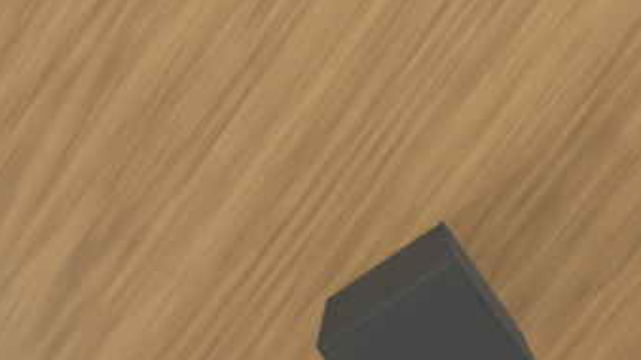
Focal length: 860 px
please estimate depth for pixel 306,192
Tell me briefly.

24.6 centimeters, roughly.

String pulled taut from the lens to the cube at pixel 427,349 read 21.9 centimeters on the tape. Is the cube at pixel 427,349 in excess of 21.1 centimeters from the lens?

Yep.

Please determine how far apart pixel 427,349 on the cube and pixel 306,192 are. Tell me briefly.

Straight line: 6.4 centimeters.

